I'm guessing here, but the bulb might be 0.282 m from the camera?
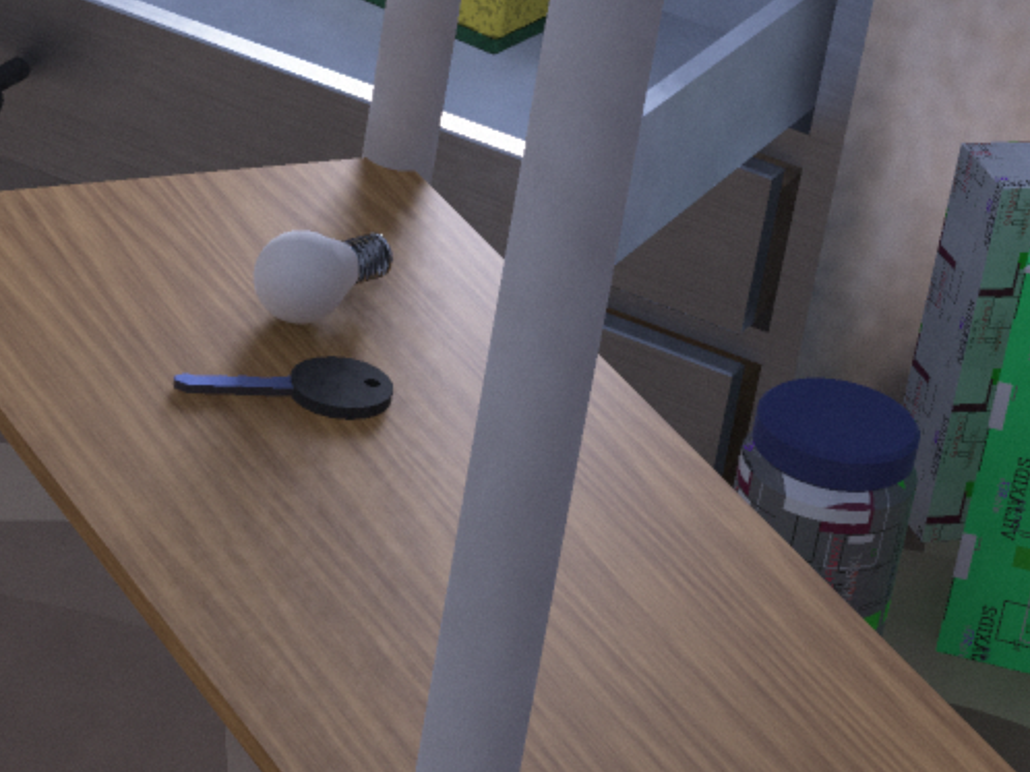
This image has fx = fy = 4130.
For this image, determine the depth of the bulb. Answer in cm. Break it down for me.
True span ≈ 2.0 cm
Edge pixels: (322, 236), (322, 317)
Span in the image = 317 - 236 = 81 px
Depth = focal length * true span / span in the image = 4130 * 2.0 / 81 = 102.0 cm
